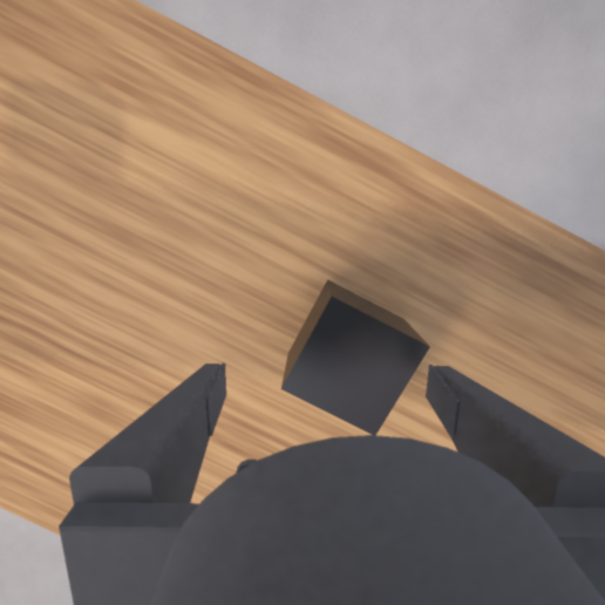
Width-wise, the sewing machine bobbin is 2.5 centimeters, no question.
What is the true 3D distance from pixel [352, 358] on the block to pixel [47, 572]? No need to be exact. 23 centimeters
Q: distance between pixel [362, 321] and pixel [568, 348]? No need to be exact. 11 centimeters
